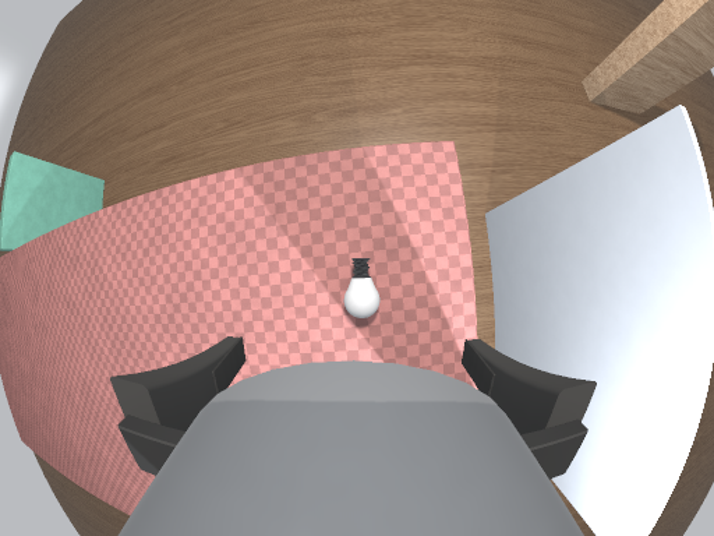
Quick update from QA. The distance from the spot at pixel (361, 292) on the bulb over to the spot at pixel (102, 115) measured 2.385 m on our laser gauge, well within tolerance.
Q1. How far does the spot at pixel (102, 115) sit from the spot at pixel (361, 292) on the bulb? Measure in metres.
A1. Using the given value, 2.385 m.

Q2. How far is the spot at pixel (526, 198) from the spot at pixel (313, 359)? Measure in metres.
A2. I get 0.776 m.

